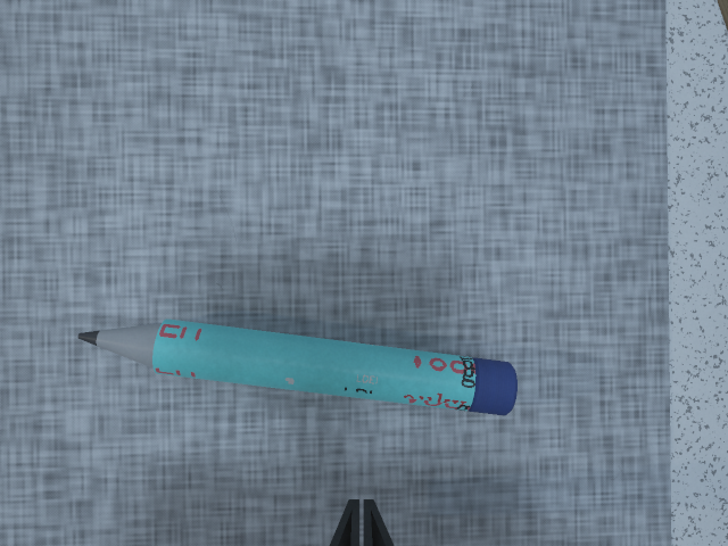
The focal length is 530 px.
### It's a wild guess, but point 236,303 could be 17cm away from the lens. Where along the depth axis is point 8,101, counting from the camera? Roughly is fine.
15cm

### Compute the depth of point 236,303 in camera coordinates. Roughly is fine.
15cm

